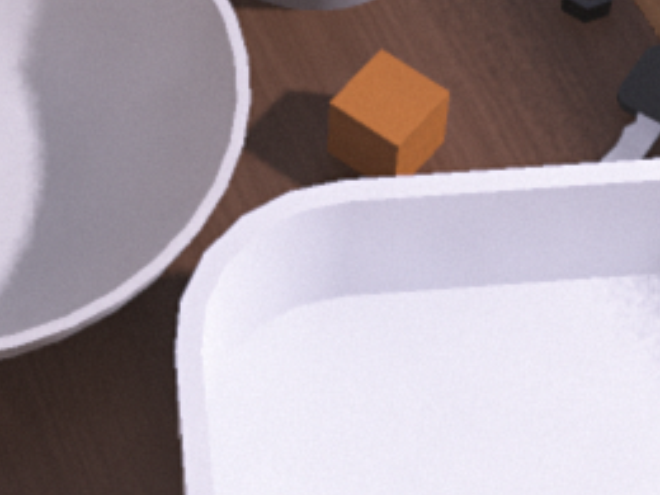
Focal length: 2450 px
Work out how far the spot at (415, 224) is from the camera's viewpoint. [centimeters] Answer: 56.8 centimetres.
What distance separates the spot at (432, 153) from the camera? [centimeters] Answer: 62 centimetres.
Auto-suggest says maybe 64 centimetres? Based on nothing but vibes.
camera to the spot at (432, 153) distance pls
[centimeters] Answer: 62 centimetres.
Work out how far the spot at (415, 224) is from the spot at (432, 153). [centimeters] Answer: 5.5 centimetres.
